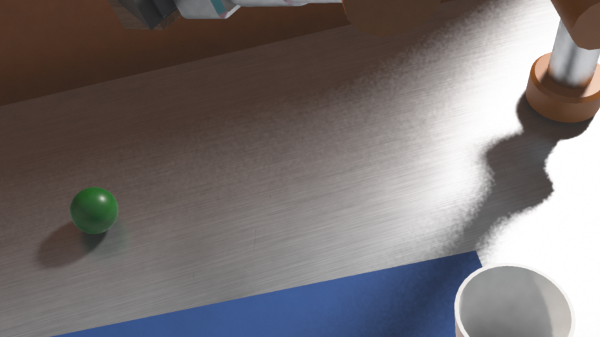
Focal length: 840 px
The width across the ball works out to 1.6 inches.
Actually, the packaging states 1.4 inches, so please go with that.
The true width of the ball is 1.4 inches.
